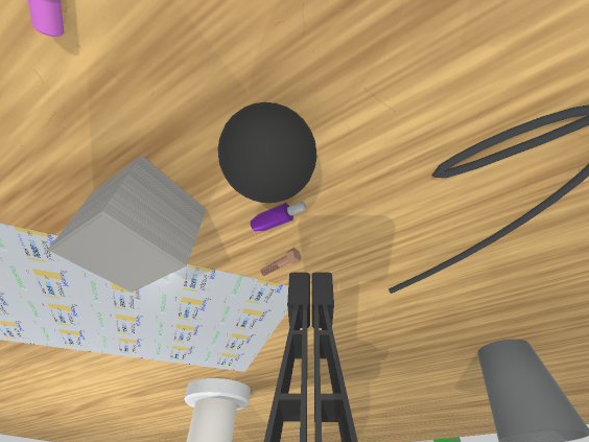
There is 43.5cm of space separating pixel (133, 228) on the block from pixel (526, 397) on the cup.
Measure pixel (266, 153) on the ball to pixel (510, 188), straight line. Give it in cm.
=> 18.1
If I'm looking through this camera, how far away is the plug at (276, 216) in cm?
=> 21.8
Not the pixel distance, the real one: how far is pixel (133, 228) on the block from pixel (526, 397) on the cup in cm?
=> 43.5
